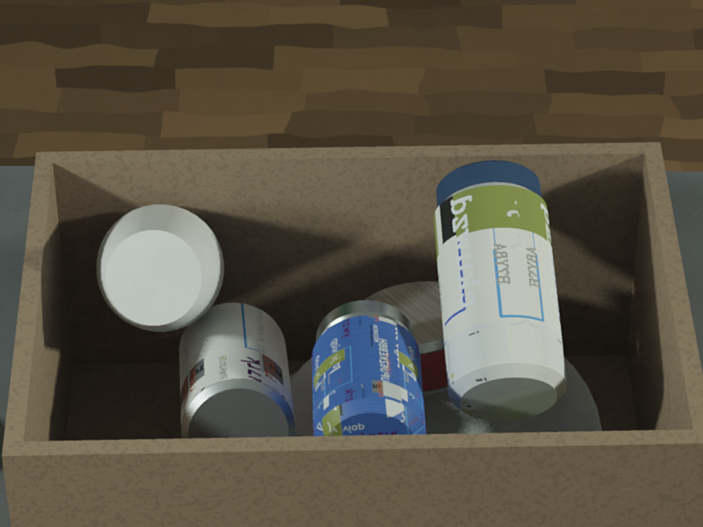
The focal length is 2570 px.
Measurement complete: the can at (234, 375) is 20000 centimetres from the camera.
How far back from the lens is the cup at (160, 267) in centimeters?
About 147 centimetres
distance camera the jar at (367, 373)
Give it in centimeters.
About 143 centimetres
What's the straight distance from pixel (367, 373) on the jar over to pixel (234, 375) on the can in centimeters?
About 9 centimetres
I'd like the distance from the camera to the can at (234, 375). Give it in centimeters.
Roughly 148 centimetres. The 20000 centimetres figure must have the wrong number or unit.
